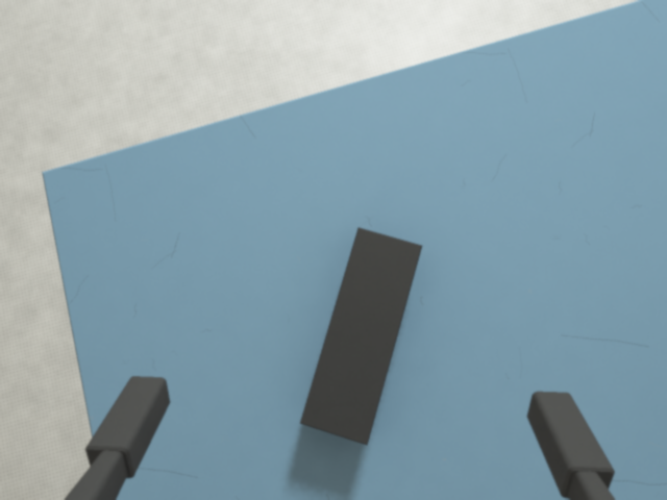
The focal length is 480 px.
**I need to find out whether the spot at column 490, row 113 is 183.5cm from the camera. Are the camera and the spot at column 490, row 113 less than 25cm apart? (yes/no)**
no

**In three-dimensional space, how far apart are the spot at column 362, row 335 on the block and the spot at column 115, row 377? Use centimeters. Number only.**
16.3

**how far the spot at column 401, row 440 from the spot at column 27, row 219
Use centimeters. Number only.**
123.2

